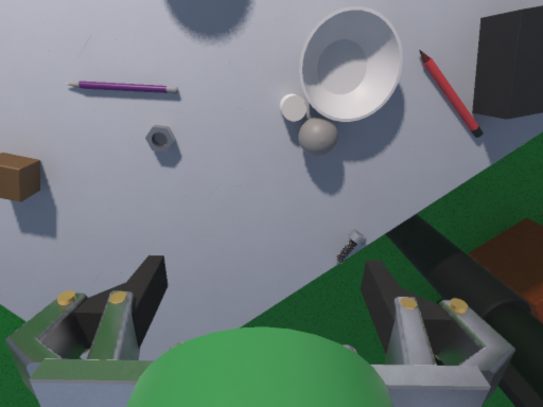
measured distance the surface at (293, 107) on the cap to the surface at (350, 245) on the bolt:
193 mm
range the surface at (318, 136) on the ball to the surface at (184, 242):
214 mm
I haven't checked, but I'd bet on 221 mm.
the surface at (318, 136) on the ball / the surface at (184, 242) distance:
214 mm
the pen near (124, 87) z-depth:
320 mm
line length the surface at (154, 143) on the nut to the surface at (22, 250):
219 mm
